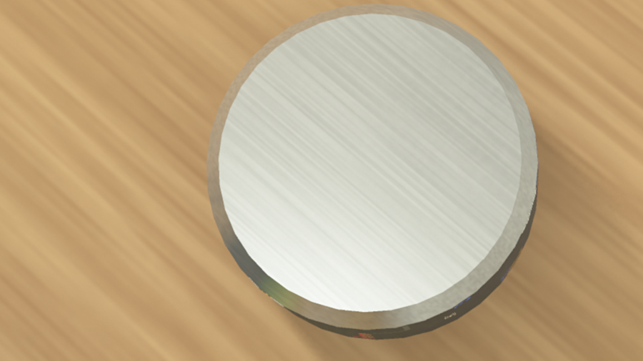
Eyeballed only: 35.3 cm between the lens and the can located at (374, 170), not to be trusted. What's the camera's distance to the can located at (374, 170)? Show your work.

True span ≈ 8.4 cm
Edge pixels: (206, 171), (538, 171)
Span in the image = 538 − 206 = 332 px
Focal length ≈ 1590 px
Distance = focal length × true span / span in the image = 1590 × 8.4 / 332 = 40.2 cm
